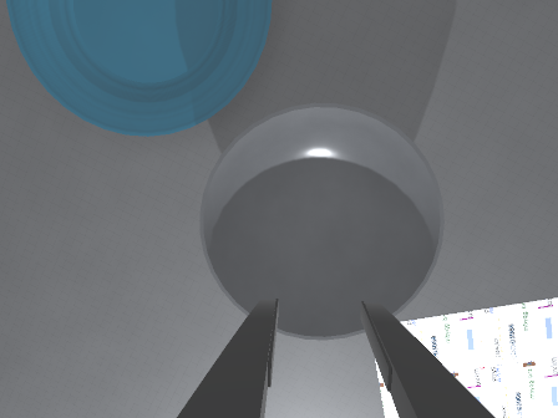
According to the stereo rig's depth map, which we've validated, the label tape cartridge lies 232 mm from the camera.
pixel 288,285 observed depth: 314 mm
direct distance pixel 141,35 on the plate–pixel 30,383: 382 mm
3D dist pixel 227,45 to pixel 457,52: 201 mm
